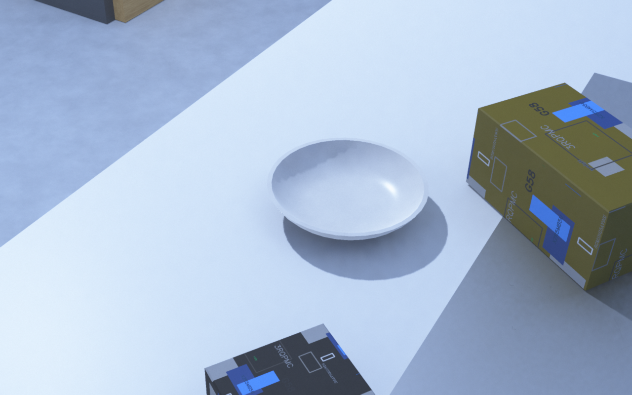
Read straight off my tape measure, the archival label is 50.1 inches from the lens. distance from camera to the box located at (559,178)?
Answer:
20.1 inches.
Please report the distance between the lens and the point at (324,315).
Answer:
19.7 inches.
